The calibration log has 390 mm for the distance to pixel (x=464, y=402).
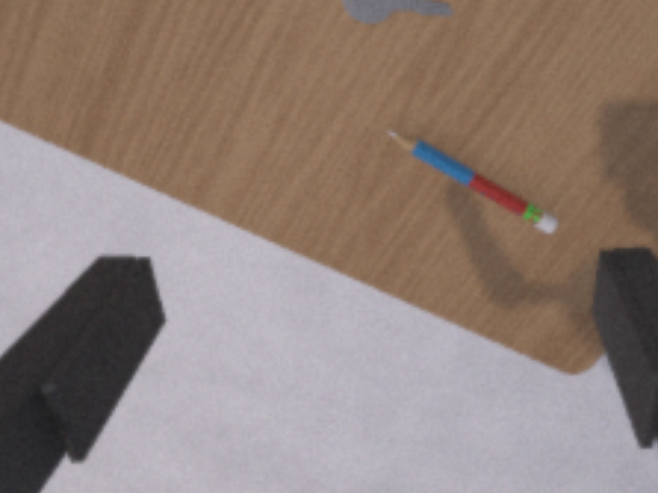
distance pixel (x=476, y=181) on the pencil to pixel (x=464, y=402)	168 mm
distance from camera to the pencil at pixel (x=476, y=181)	285 mm
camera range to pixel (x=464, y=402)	390 mm
